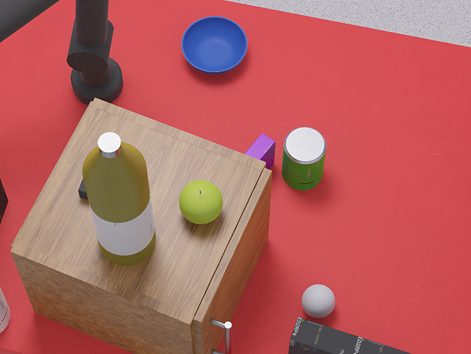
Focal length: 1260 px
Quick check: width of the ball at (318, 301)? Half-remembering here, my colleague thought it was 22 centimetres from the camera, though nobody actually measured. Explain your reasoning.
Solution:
Distance ≈ 211.5 cm
Endpoints: (301, 301), (334, 301)
Apparent size = 334 − 301 = 33 px
Actual size = distance × apparent size / focal length = 211.5 × 33 / 1260 = 5.5 cm
